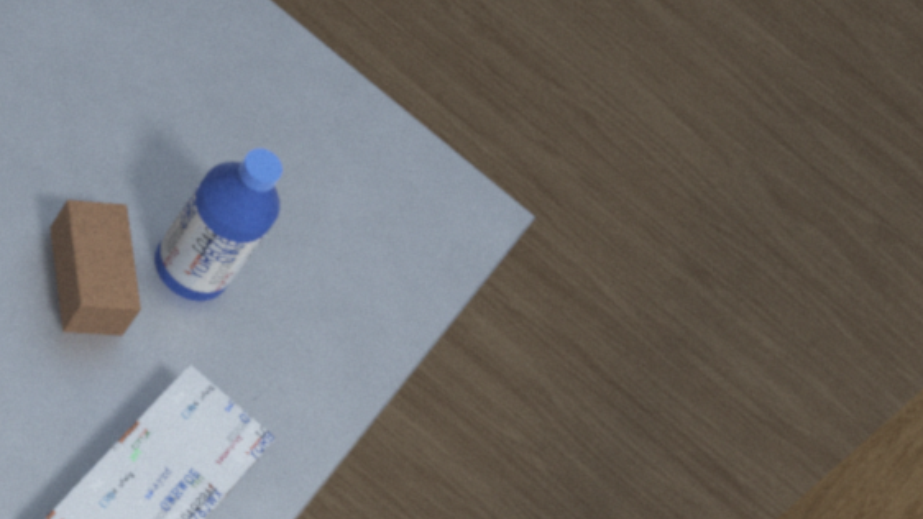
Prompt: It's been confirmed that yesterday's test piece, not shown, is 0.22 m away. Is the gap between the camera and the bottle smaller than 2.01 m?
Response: Nope.

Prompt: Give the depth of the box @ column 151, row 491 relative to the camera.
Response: Roughly 2.42 m.

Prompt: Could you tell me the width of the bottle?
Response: 0.06 m, roughly.

